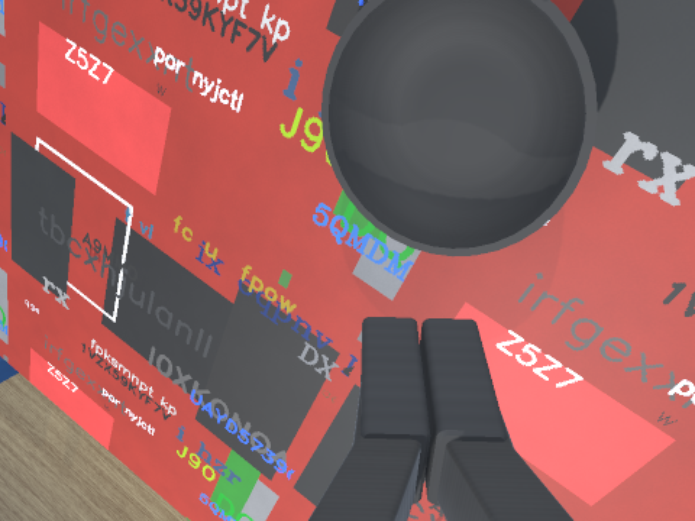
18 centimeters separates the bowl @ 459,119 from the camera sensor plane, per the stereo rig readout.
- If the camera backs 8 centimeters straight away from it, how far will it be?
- That would be 26 centimeters.
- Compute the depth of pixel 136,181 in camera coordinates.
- Depth: 27.7 centimeters.
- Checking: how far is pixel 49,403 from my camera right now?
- The camera is 227.2 centimeters from pixel 49,403.
